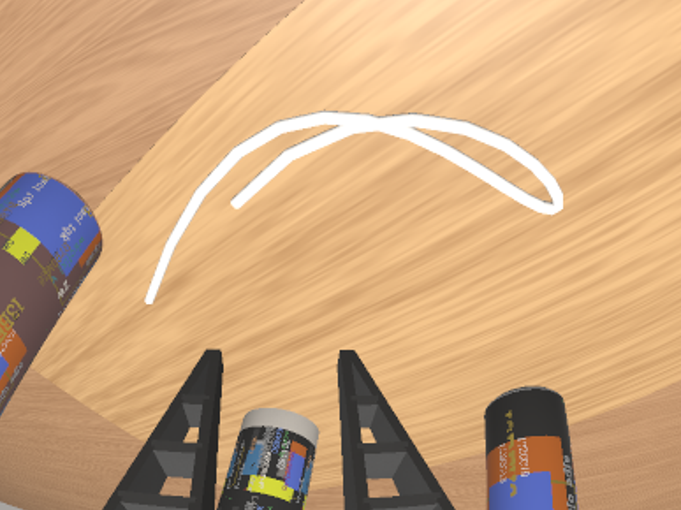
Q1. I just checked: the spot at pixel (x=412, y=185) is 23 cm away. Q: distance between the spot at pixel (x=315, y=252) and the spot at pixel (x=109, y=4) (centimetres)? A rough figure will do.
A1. I get 17 cm.

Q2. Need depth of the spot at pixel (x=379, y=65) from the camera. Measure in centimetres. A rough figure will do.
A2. 19 cm from the camera.

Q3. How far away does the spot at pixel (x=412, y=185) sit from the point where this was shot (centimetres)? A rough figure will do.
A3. From what you told me, 23 cm.

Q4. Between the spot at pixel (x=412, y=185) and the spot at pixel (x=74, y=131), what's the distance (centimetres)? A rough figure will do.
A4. Straight line: 18 cm.

